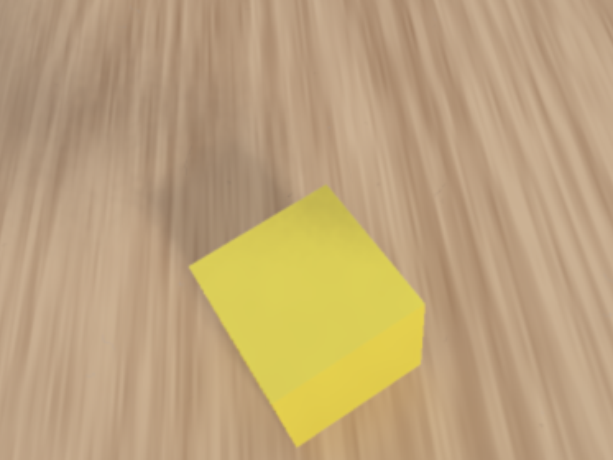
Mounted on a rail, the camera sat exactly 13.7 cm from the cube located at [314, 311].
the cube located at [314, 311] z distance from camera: 13.7 cm
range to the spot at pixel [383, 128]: 20.4 cm
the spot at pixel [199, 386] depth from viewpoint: 17 cm
